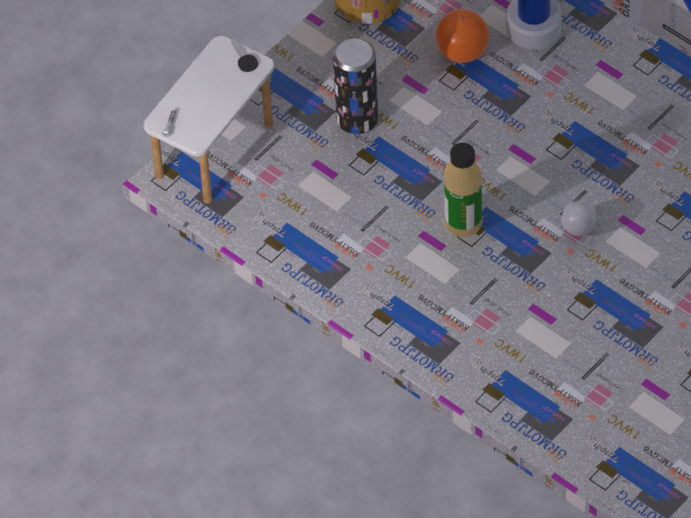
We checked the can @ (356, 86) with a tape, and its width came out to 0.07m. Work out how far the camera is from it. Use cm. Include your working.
Physical size = 7.0 cm (your figure)
Endpoints: (335, 87), (376, 85)
Apparent size = √((376 − 335)² + (87 − 85)²) = 41 px
Focal length ≈ 4250 px
Depth = focal length × physical size / apparent size = 4250 × 7.0 / 41 = 725.6 cm
